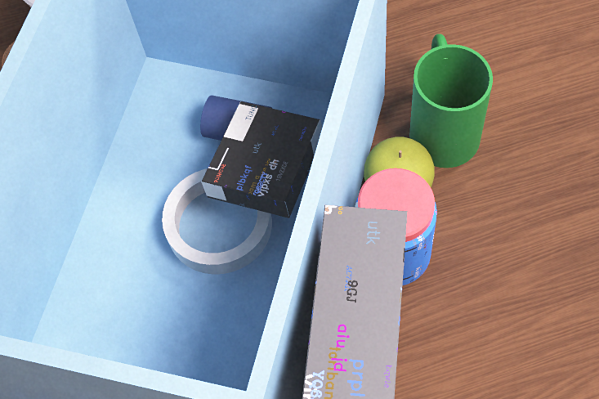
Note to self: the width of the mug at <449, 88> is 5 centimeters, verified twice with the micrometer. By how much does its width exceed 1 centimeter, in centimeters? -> 4 centimeters
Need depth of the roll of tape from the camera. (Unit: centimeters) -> 64 centimeters
